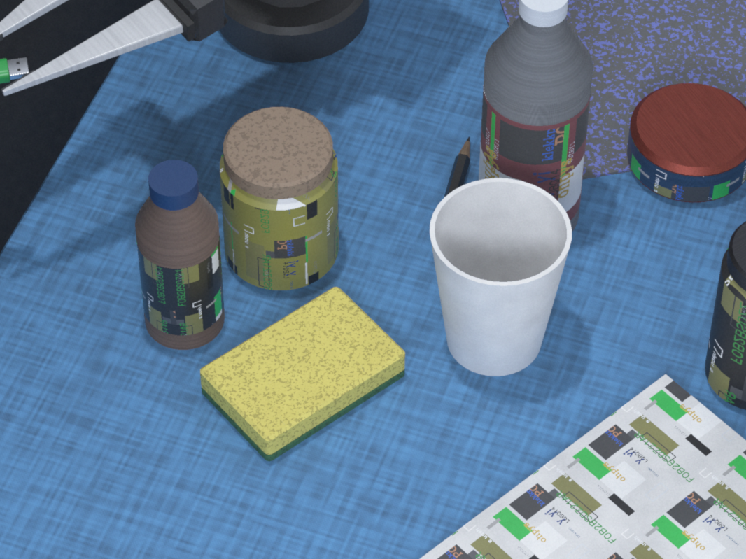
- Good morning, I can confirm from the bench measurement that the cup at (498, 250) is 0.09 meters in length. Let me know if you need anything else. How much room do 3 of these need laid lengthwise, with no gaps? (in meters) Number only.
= 0.27
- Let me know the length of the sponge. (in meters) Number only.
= 0.08
